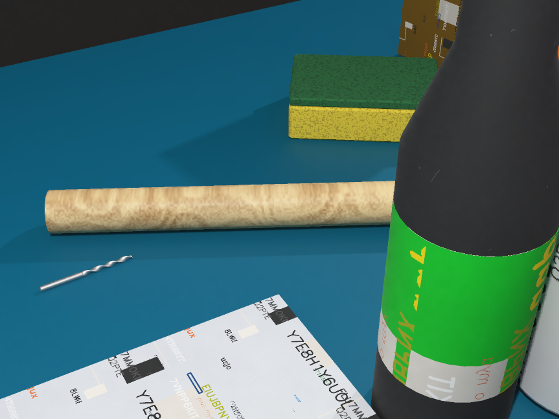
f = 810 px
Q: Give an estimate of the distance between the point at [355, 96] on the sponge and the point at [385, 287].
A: They're about 238 millimeters apart.
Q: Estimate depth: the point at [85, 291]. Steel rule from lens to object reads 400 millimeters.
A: That's 400 millimeters.
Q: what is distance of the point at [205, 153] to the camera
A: 501 millimeters from the camera.
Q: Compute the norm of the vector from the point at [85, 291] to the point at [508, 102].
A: I get 243 millimeters.
